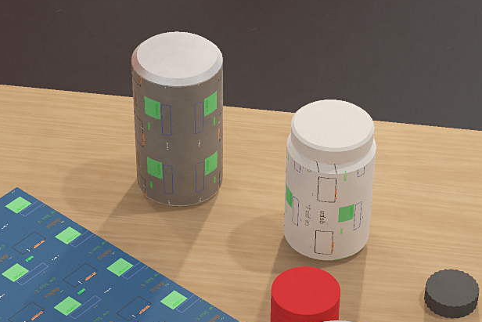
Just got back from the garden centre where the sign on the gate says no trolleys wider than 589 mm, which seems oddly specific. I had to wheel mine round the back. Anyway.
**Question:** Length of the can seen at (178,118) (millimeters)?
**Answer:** 133

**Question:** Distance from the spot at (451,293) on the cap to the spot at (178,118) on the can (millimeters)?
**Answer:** 235

